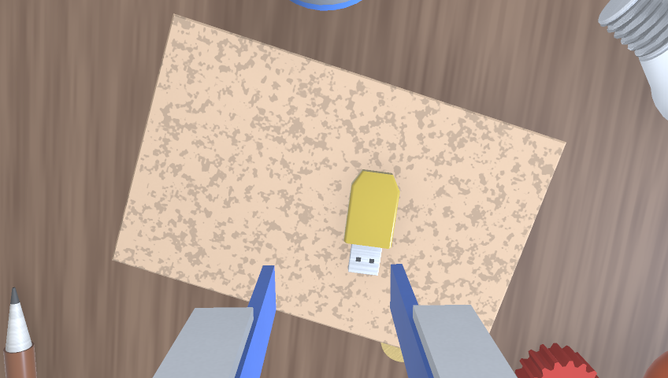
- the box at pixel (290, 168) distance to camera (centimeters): 19.9
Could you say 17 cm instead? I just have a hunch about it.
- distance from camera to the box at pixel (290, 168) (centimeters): 19.9
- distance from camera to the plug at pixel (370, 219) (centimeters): 19.3
